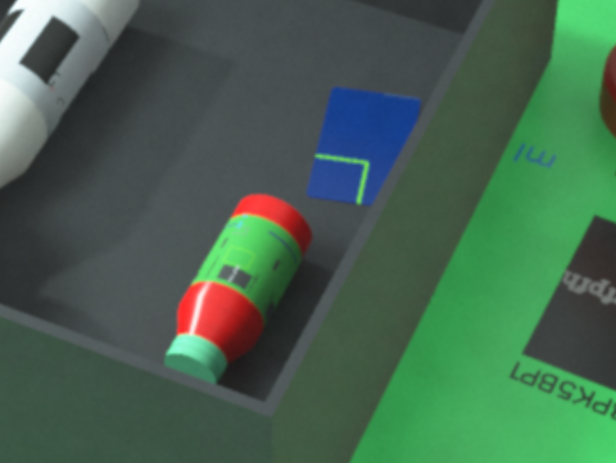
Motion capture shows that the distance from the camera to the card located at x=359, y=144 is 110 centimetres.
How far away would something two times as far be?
220 centimetres
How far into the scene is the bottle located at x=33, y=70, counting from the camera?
106.4 centimetres
